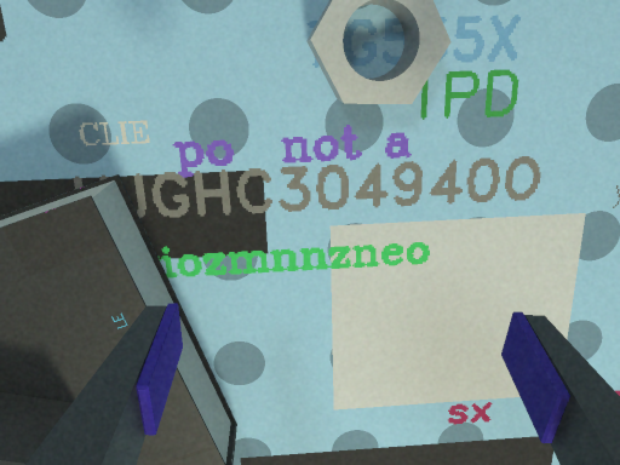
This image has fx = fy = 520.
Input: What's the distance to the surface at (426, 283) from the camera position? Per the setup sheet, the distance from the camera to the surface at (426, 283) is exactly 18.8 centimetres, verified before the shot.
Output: 18.8 centimetres.
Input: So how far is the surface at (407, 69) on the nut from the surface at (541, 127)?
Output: 5.7 centimetres.
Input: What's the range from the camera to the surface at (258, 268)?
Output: 18.2 centimetres.
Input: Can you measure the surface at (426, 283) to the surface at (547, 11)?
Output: 9.6 centimetres.
